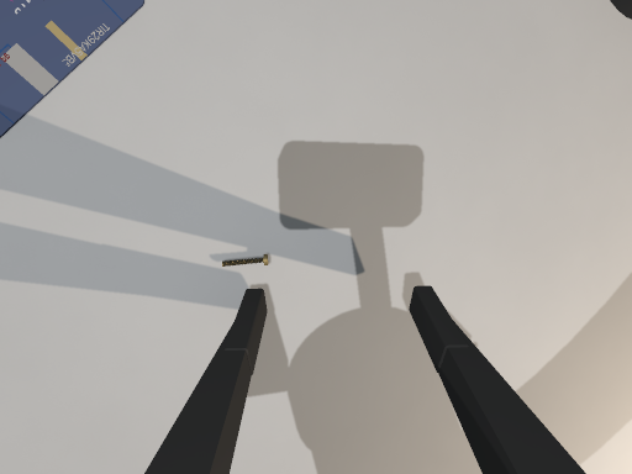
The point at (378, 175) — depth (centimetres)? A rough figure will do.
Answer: approx. 13cm
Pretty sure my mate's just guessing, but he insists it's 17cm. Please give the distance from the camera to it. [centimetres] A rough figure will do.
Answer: approx. 13cm
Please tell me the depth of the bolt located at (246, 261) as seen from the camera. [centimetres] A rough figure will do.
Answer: approx. 12cm
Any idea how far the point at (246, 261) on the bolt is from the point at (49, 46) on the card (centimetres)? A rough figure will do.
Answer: approx. 11cm
